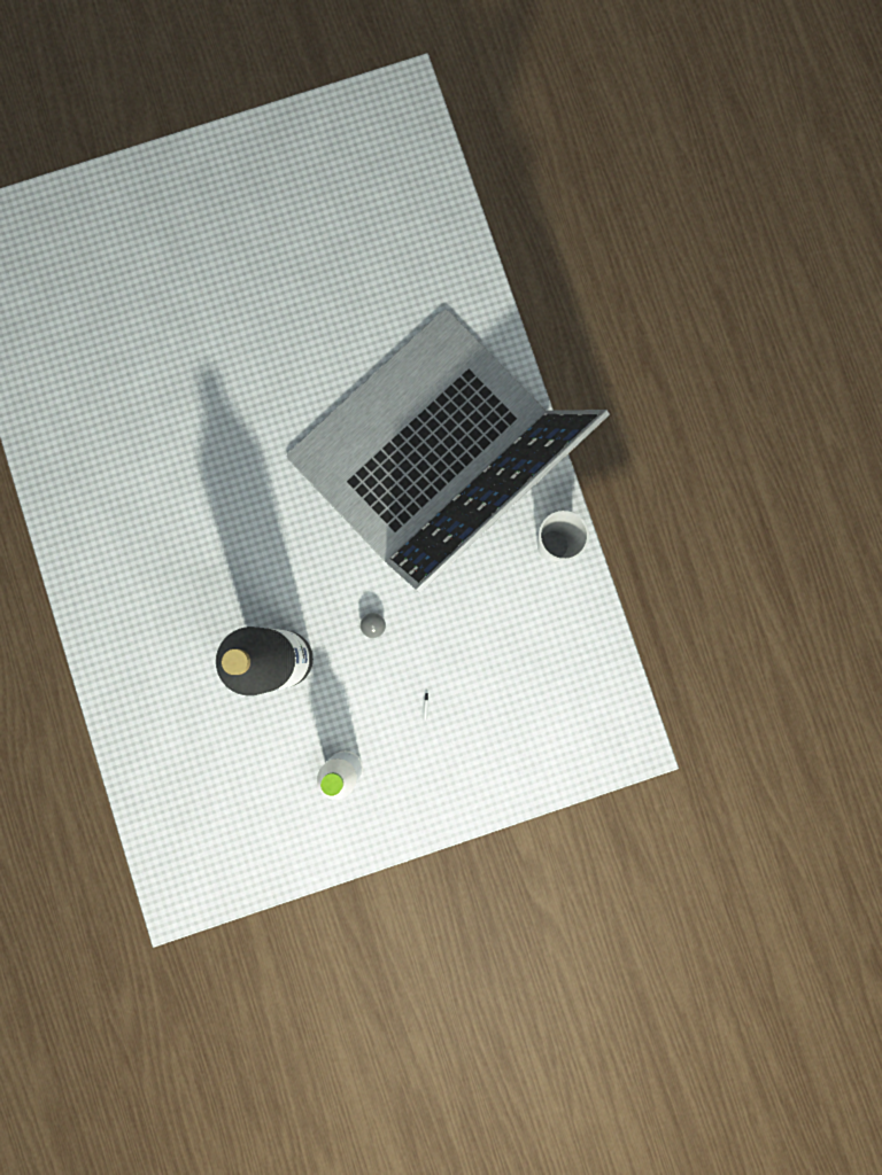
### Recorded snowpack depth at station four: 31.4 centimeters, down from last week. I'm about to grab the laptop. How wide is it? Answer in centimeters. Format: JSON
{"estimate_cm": 34.5}

